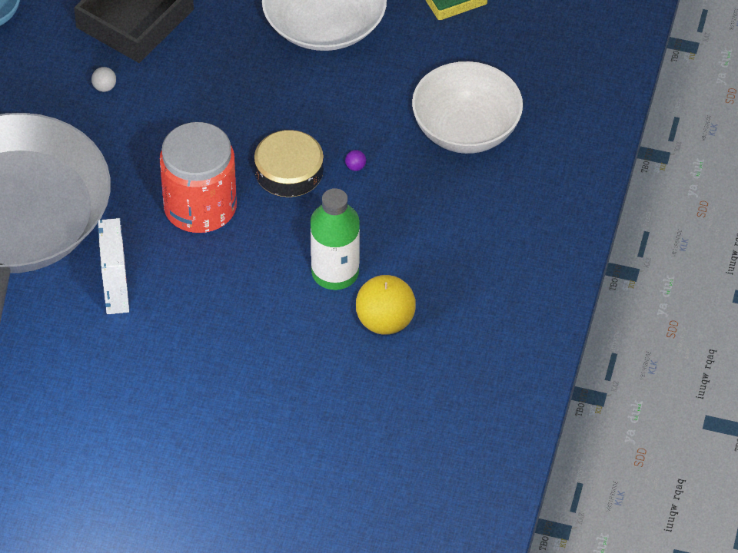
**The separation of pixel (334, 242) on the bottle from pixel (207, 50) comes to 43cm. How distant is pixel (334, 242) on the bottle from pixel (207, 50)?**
43cm

